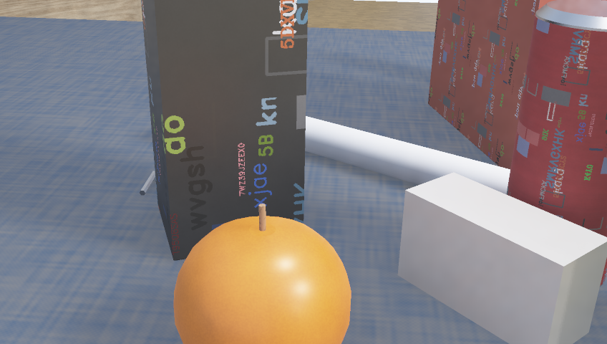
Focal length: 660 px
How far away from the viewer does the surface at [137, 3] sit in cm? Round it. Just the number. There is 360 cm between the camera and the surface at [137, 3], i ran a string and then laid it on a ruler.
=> 360
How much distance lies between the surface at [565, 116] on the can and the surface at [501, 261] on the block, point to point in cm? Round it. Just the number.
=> 7
